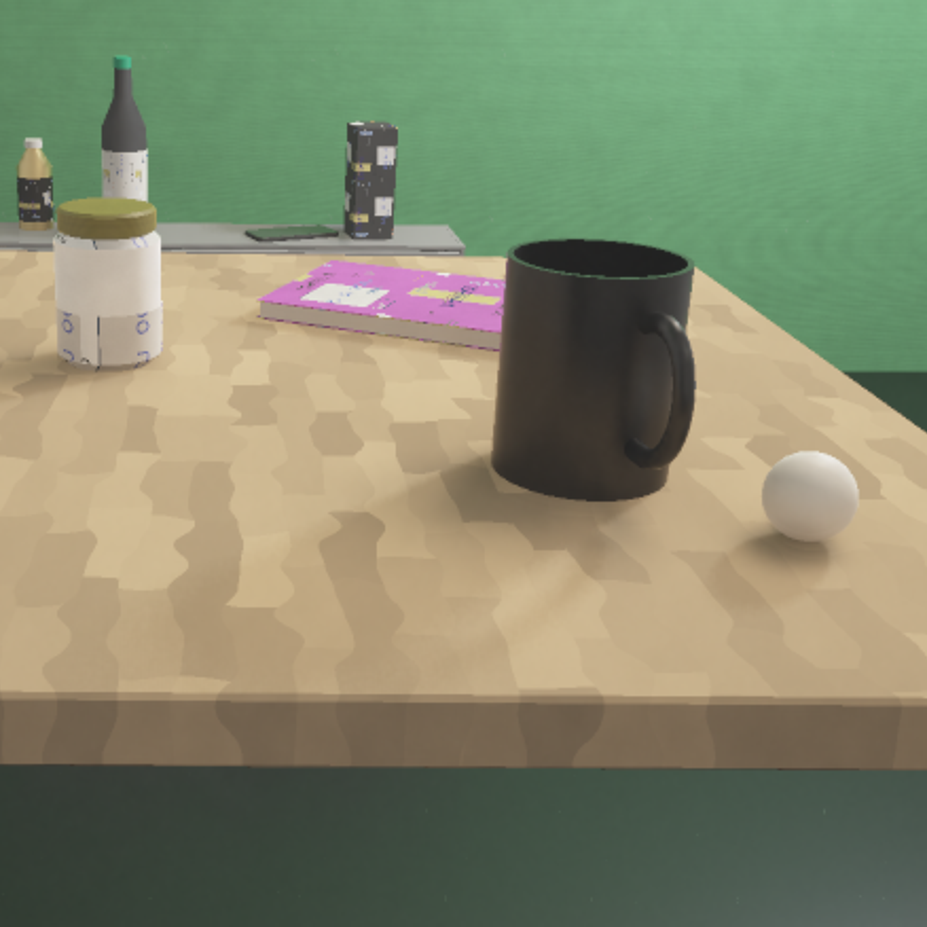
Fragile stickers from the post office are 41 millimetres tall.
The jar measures 62 millimetres across.
